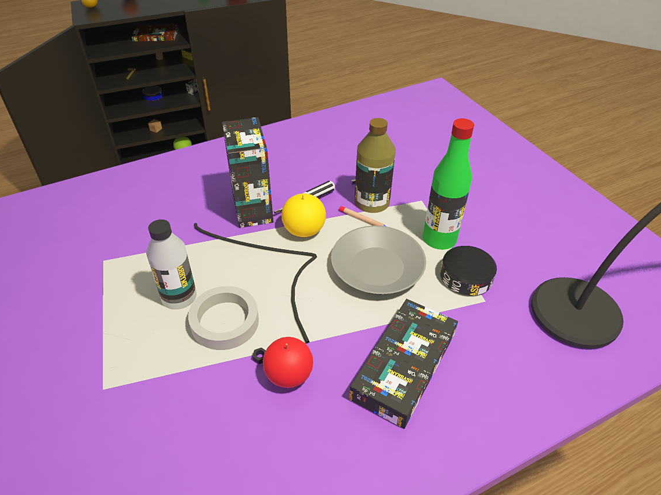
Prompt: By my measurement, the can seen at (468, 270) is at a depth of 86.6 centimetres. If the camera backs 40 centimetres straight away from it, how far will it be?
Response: That would be 126.6 centimetres.

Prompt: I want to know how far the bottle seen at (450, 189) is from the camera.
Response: It's 85.5 centimetres away.

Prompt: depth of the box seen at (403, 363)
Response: 74.4 centimetres.

